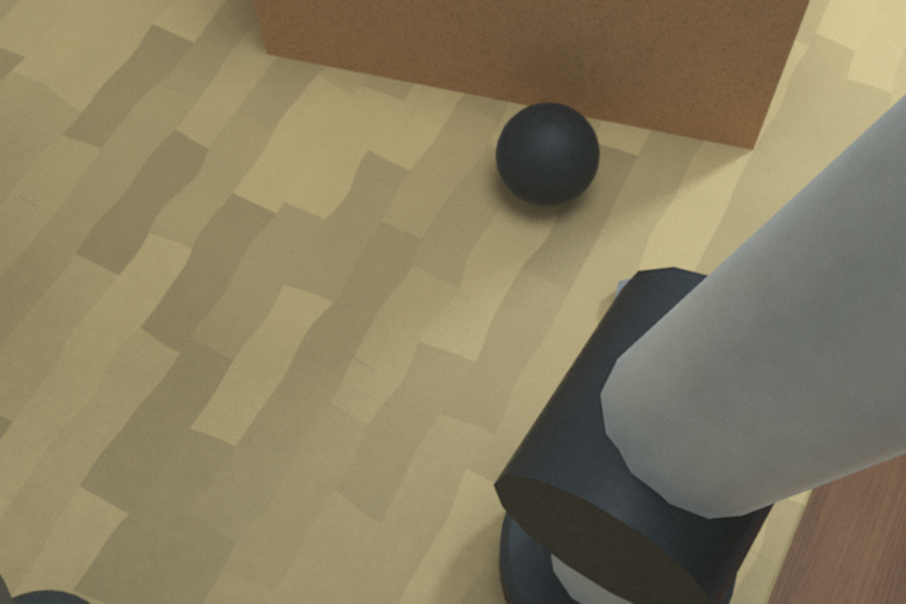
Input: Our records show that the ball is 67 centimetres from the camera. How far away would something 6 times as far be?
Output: 402 centimetres
